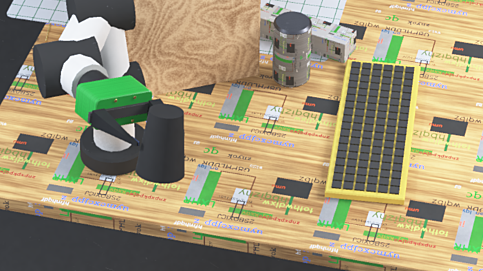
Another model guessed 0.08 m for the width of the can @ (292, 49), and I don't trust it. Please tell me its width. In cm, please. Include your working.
Depth: about 365.6 cm
Edge pixels: (273, 48), (310, 49)
Apparent size = sqrt((310 - 273)^2 + (49 - 48)^2) = 37 px
Focal length: about 2120 px
True size = depth * apparent size / focal length = 365.6 * 37 / 2120 = 6.4 cm
